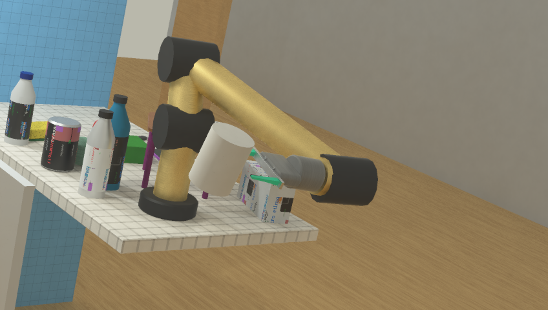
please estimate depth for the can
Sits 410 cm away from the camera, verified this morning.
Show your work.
Depth ≈ 410.0 cm (your figure)
There's nothing to calculate: the depth is 410.0 cm.
